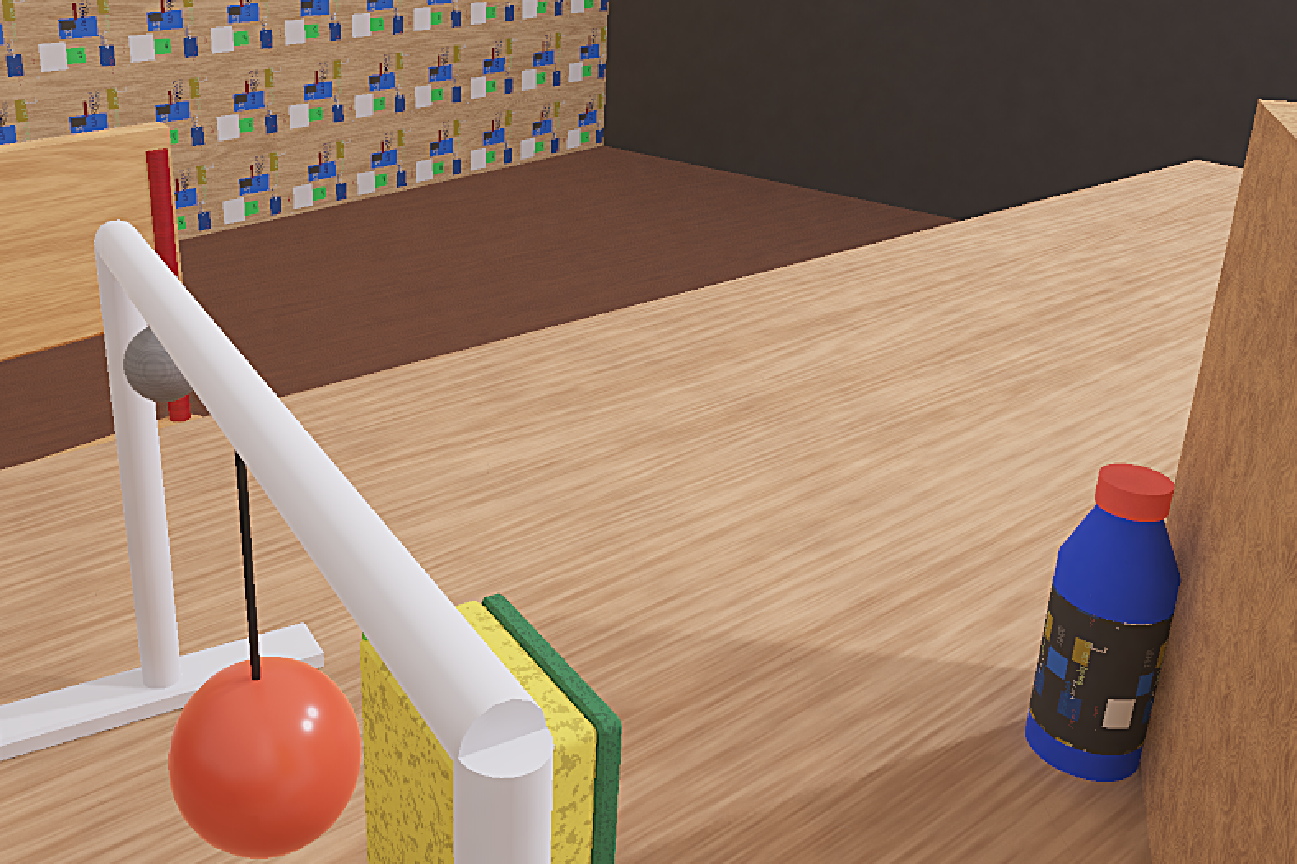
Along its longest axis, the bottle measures 15 centimetres.
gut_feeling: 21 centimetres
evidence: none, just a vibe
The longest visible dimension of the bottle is 15 centimetres.
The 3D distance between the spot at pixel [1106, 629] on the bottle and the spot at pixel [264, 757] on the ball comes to 37.4 centimetres.
